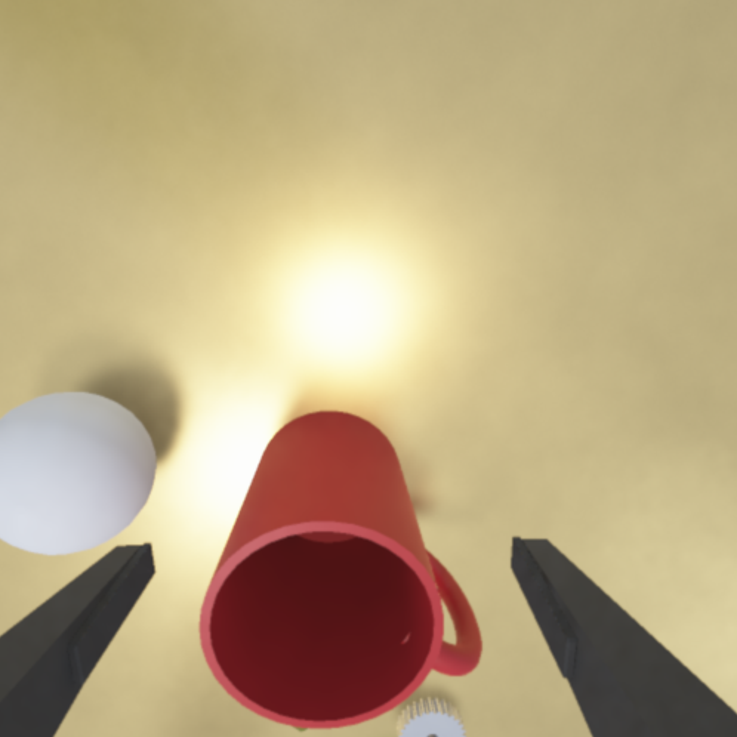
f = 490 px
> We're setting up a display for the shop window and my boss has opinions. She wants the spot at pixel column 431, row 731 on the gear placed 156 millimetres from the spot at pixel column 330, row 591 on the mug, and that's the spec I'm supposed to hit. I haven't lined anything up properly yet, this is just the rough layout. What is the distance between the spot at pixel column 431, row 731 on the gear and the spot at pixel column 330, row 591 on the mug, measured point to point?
134 millimetres
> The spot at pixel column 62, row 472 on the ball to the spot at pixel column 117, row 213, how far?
Around 111 millimetres, point to point.
